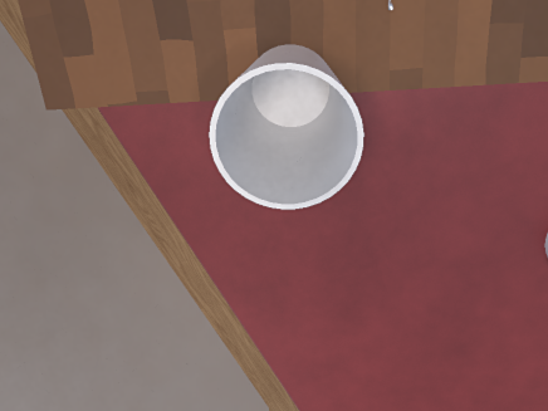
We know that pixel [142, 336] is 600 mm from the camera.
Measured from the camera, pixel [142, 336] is 600 mm away.
